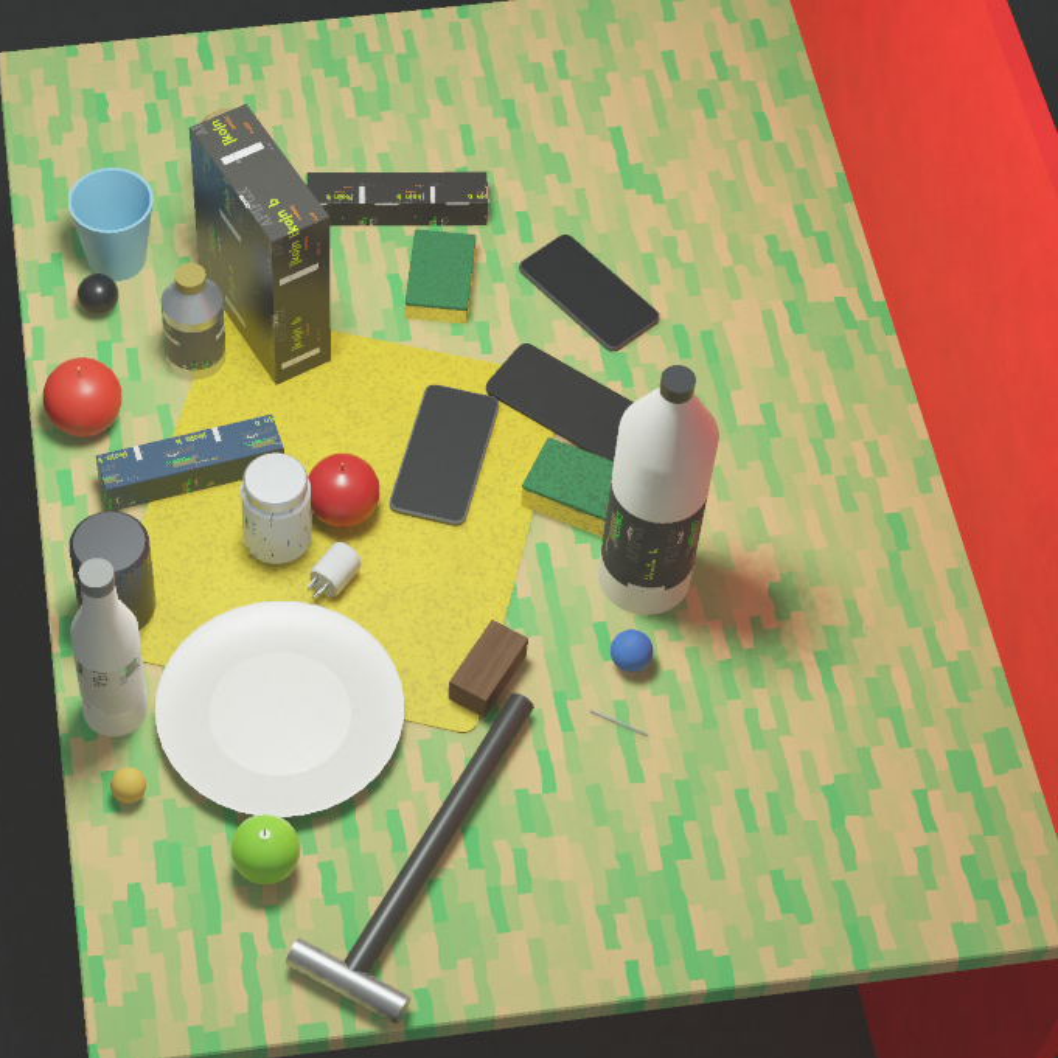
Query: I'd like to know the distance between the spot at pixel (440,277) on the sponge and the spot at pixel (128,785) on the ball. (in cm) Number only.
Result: 66
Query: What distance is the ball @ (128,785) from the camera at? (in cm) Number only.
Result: 239
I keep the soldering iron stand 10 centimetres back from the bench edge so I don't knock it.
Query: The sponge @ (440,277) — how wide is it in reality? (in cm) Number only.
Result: 6
